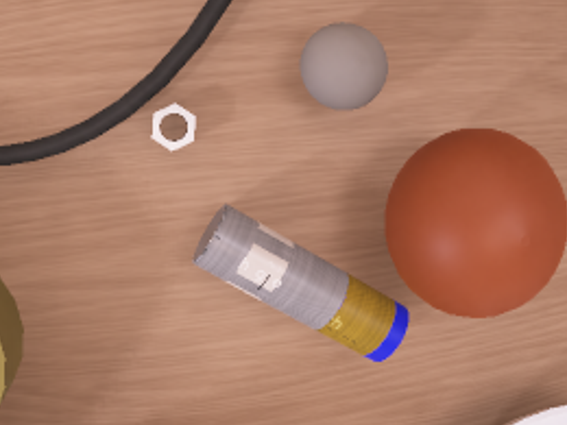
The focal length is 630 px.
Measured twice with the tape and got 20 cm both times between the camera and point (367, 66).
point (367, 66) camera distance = 20 cm
